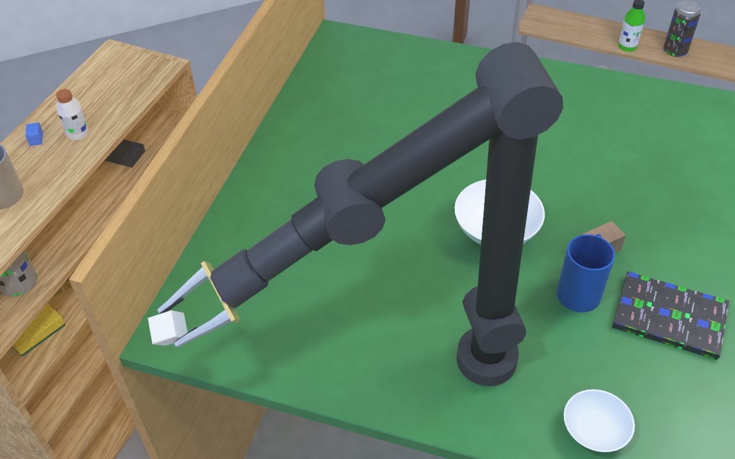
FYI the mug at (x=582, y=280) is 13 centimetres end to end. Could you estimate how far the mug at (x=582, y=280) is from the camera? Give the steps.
Actual span = 13.0 cm, as given
Endpoints: (575, 311), (595, 235)
Apparent span = sqrt((595 - 575)^2 + (311 - 235)^2) = 79 px
Focal length: about 840 px
Depth = focal length * actual span / apparent span = 840 * 13.0 / 79 = 138.2 cm
